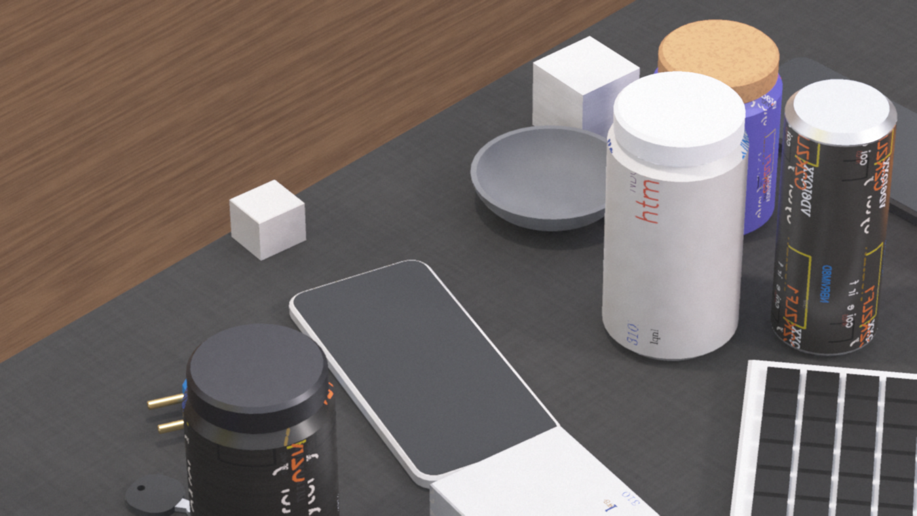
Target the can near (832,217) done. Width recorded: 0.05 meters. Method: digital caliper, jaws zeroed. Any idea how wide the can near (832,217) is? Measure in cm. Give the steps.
Physical size: about 5.0 cm, as given
There's nothing to calculate: the width is 5.0 cm.
